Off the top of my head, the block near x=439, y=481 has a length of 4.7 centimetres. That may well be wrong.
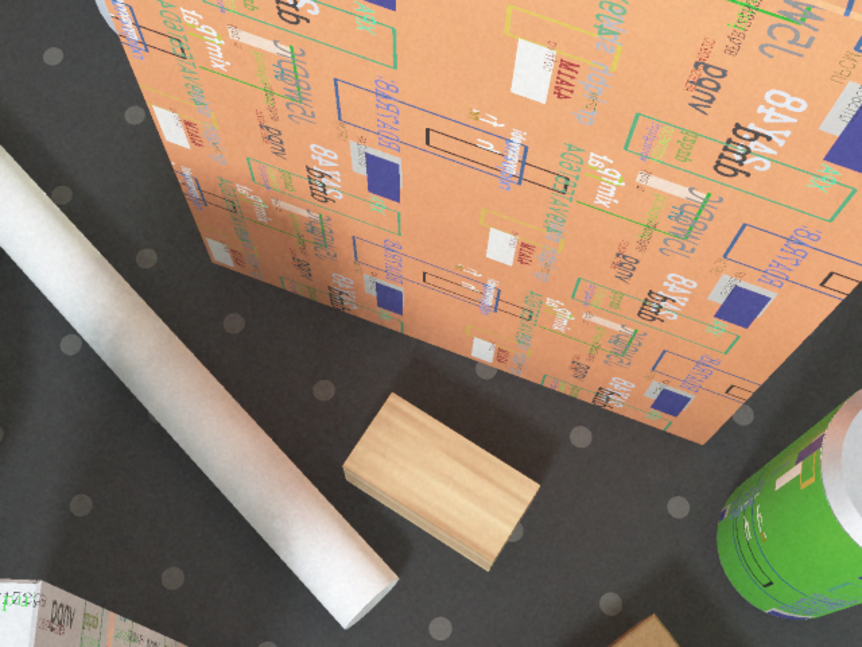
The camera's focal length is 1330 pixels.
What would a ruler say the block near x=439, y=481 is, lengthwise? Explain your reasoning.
Depth ≈ 45.1 cm
Endpoints: (365, 432), (513, 528)
Apparent size = √((513 - 365)² + (528 - 432)²) = 176 px
True size = depth × apparent size / focal length = 45.1 × 176 / 1330 = 6.0 cm
